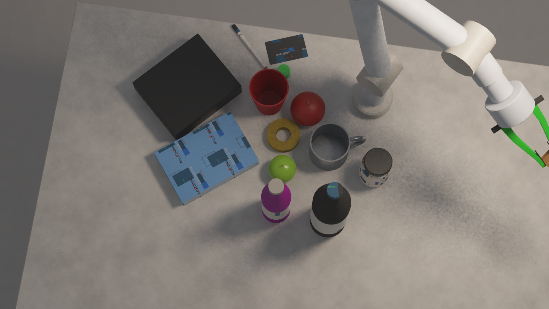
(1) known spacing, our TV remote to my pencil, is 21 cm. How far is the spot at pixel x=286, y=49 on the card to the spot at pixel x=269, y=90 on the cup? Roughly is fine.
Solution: They're about 10 cm apart.
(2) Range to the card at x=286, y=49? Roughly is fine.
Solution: 246 cm from the camera.
